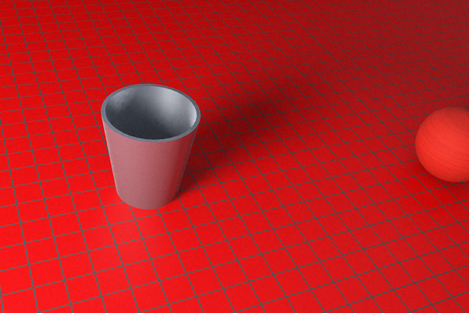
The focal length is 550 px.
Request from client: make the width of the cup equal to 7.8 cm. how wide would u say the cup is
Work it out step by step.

Depth ≈ 39.1 cm
Edge pixels: (109, 153), (194, 136)
Apparent size = √((194 − 109)² + (153 − 136)²) = 87 px
True size = depth × apparent size / focal length = 39.1 × 87 / 550 = 6.2 cm
